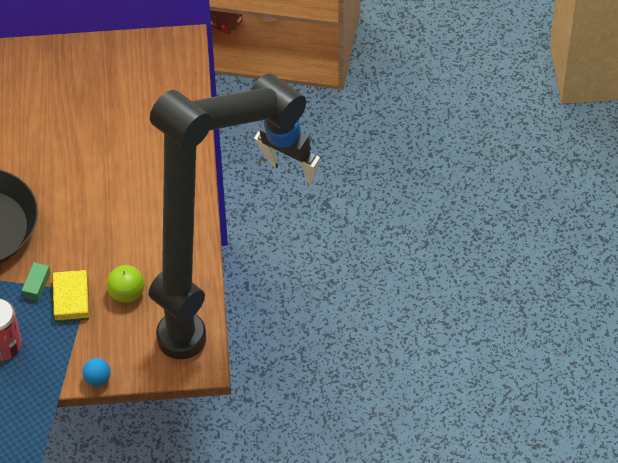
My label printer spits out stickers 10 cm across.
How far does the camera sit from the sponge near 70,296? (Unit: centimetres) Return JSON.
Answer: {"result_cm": 391}
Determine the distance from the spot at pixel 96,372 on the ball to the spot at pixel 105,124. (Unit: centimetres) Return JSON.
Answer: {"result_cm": 63}
